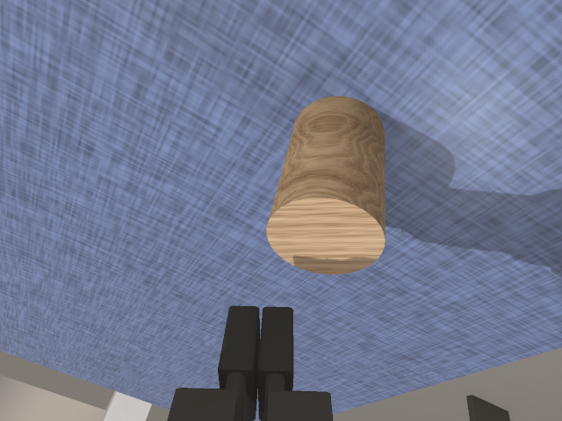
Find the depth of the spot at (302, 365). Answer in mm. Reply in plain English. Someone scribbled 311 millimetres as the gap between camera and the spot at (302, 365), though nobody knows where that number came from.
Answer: The scene depth at the spot at (302, 365) is 358 millimetres.
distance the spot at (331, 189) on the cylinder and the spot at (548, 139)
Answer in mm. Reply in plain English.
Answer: The spot at (331, 189) on the cylinder and the spot at (548, 139) are 100 millimetres apart.
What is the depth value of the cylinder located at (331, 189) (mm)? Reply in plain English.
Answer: The range from the camera to the cylinder located at (331, 189) is 120 millimetres.
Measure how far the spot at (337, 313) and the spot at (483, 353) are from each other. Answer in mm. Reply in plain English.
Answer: The 3D distance between the spot at (337, 313) and the spot at (483, 353) comes to 111 millimetres.
